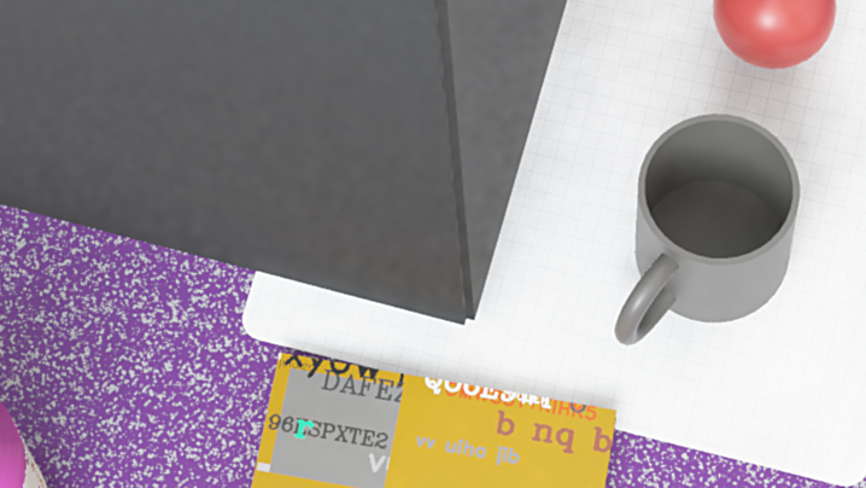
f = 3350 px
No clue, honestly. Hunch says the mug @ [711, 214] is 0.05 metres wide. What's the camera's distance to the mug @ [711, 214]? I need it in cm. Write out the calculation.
Real size: about 6.8 cm
Edge pixels: (635, 223), (790, 248)
Size in the image = sqrt((790 - 635)^2 + (248 - 223)^2) = 157 px
Distance from the camera = focal length * real size / size in the image = 3350 * 6.8 / 157 = 145.1 cm
